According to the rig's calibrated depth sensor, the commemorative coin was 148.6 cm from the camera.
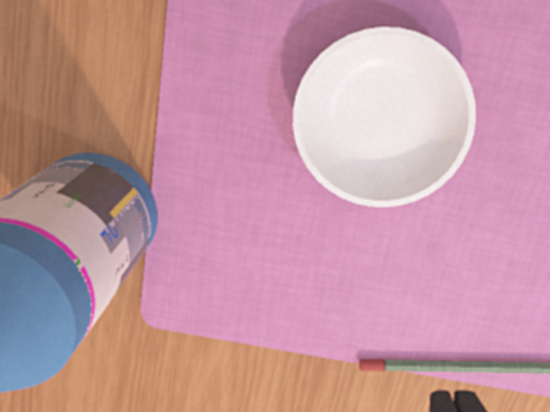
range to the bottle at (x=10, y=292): 22.2 cm.
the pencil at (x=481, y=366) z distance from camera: 34.6 cm.
